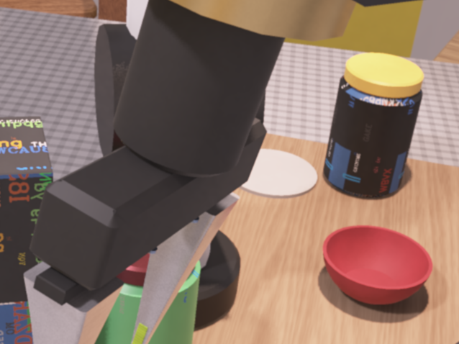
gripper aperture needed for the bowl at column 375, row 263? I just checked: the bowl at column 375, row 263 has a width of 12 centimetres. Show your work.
Actual span: about 12.0 cm (your figure)
No estimate is needed, so the answer is 12.0 cm.
